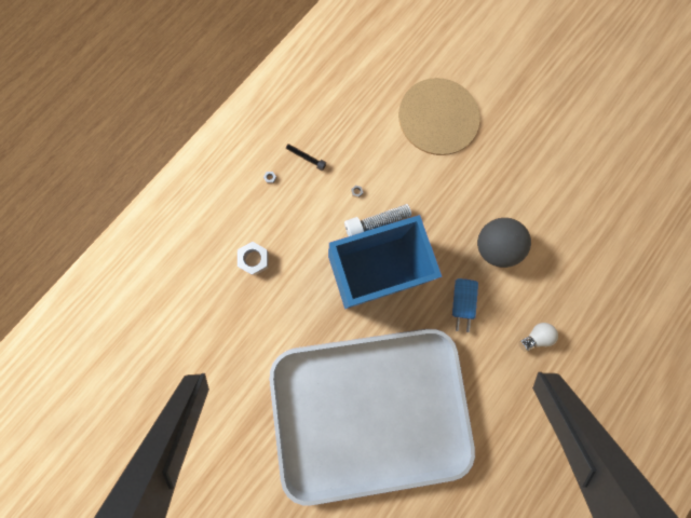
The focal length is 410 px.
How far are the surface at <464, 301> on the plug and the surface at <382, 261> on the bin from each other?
about 10.3 cm
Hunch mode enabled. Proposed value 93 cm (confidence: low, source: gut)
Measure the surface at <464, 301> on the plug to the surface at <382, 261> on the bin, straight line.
about 10.3 cm
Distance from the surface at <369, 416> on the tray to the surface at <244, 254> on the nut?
about 22.7 cm
